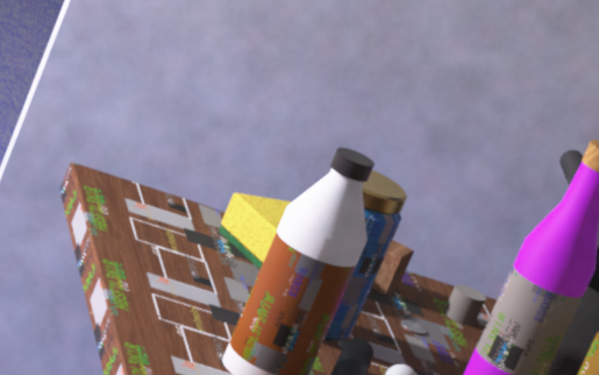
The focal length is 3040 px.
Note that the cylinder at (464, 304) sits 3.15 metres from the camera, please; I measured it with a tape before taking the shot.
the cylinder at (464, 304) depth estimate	3.15 metres.
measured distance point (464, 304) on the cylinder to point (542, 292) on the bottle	0.27 metres.
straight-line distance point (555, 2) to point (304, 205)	0.81 metres.
